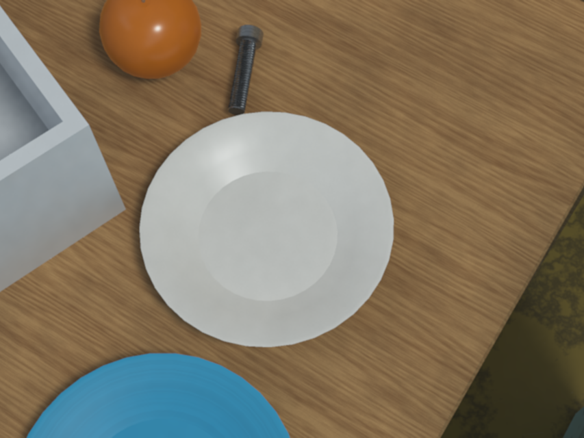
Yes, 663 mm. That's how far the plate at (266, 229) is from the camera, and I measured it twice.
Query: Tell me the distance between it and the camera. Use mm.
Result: 663 mm.
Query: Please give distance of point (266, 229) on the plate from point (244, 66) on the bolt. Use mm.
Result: 119 mm.
